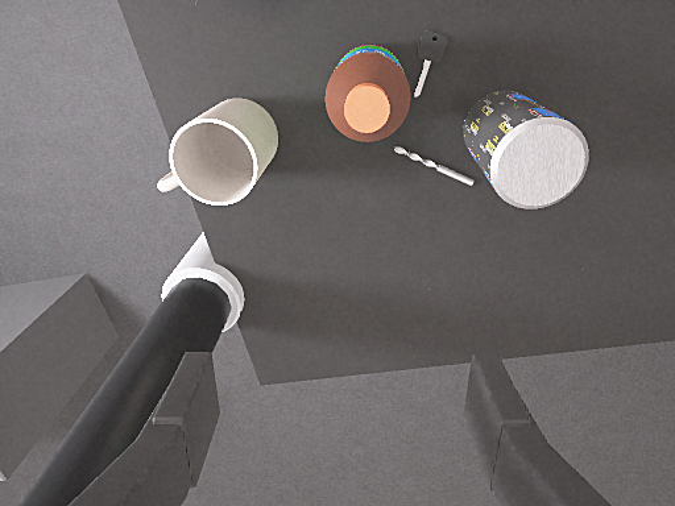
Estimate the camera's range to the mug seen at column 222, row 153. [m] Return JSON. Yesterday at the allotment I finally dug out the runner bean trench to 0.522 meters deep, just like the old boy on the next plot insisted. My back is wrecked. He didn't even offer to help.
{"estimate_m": 0.456}
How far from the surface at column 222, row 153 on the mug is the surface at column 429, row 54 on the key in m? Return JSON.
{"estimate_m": 0.212}
